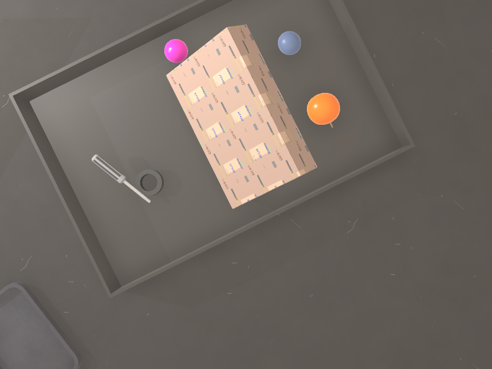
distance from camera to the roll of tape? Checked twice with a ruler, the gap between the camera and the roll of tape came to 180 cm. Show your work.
Depth ~ 180.0 cm, as given
No estimate is needed, so the answer is 180.0 cm.
